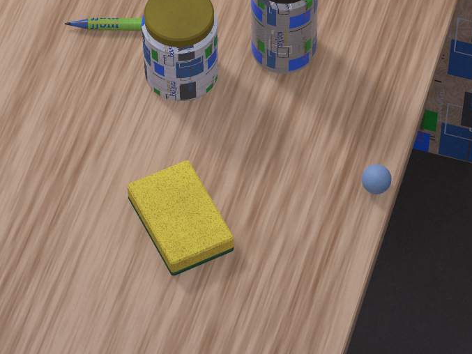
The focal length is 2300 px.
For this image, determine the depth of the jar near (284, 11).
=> The camera is 2.5 metres from the jar near (284, 11).
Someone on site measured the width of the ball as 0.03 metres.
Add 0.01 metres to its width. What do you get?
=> That would be 0.04 metres.
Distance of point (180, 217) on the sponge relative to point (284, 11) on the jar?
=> It comes to 0.23 metres.
